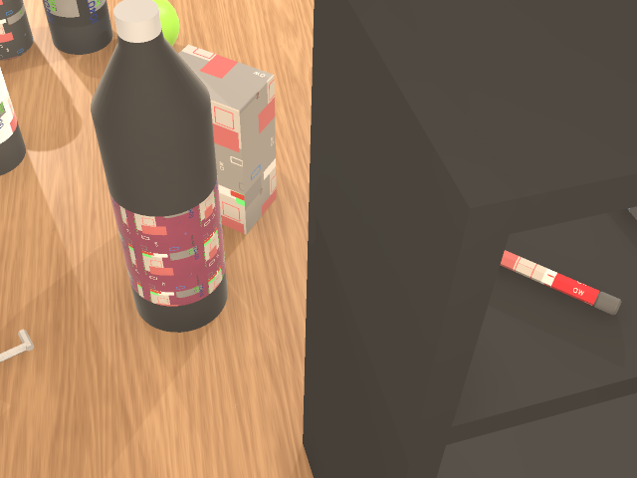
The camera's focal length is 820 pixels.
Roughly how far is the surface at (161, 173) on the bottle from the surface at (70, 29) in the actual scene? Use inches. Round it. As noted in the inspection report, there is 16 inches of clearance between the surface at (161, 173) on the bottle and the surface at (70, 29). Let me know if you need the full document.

16 inches.

